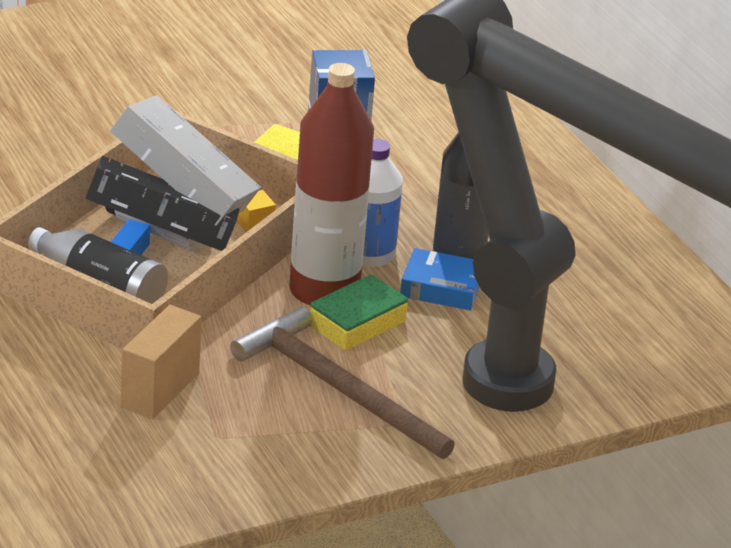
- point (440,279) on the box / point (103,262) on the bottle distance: 0.42 metres
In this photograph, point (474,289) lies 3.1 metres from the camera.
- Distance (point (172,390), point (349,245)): 0.3 metres
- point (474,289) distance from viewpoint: 3.1 metres
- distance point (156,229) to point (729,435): 0.78 metres
